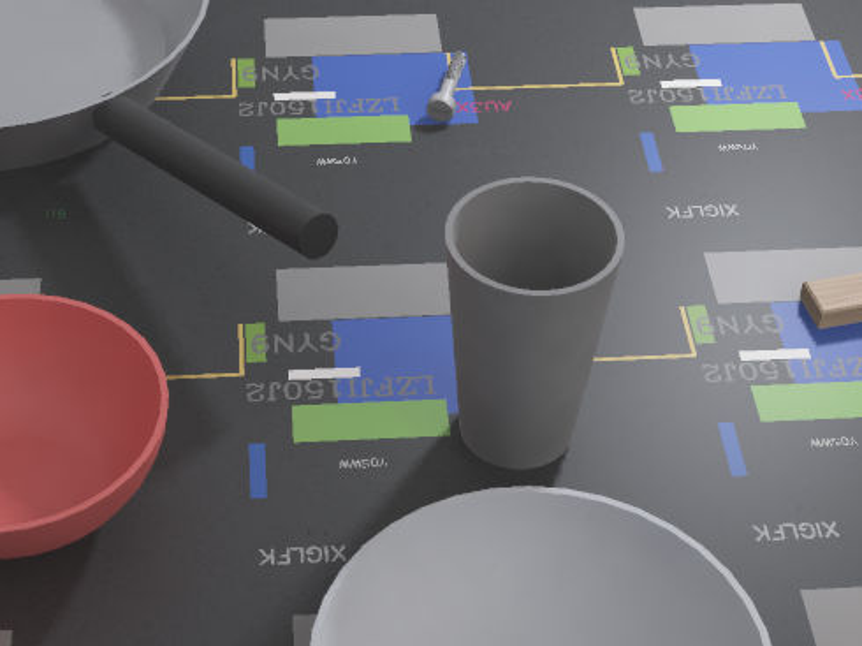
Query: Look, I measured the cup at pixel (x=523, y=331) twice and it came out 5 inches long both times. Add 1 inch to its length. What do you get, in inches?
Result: 6 inches.
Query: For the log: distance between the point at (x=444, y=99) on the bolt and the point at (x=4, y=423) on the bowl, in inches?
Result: 11.9 inches.
